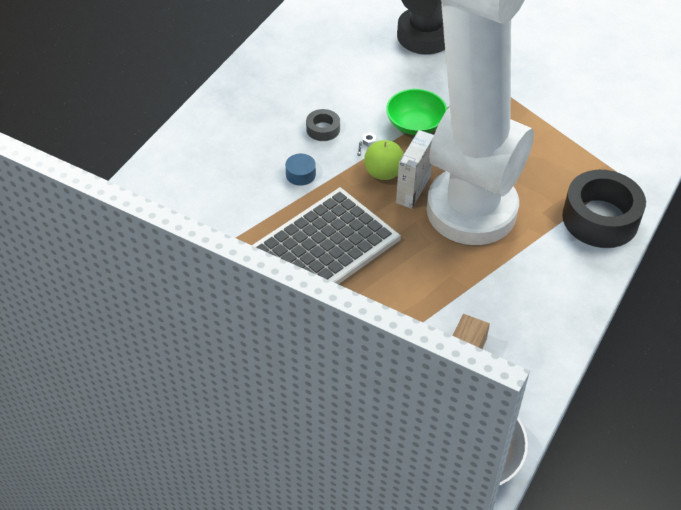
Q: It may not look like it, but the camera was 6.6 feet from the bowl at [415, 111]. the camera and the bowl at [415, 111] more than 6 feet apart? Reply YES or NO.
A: YES
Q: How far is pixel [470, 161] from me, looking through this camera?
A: about 5.5 feet
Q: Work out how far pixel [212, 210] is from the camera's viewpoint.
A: about 6.1 feet
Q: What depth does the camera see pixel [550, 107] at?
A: about 6.7 feet
